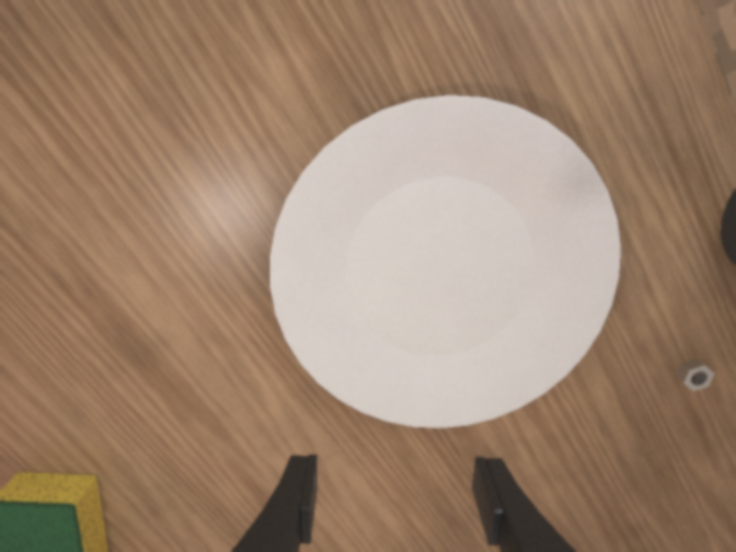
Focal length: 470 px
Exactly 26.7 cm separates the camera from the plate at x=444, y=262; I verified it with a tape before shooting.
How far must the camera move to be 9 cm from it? 17.7 cm
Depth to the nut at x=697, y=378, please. around 29.4 cm
